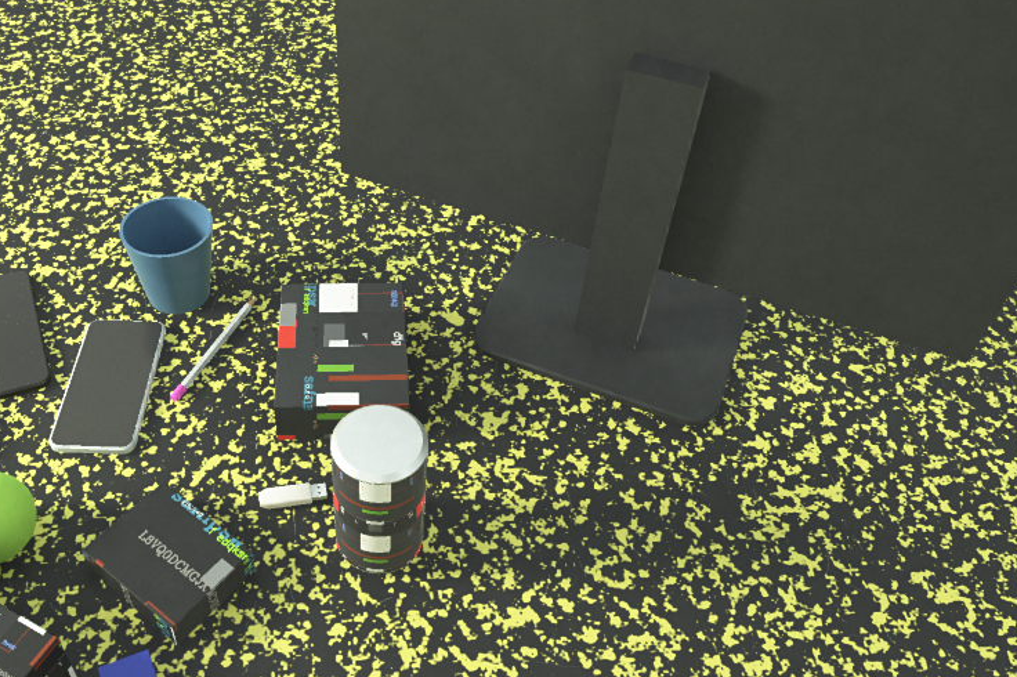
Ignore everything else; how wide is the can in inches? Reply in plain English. My estimate is 2.4 inches.
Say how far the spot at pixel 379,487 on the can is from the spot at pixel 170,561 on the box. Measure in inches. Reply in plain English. I'd say 6.8 inches.
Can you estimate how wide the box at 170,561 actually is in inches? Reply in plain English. Close to 3.9 inches.
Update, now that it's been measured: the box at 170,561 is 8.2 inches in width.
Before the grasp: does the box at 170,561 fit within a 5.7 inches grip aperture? no
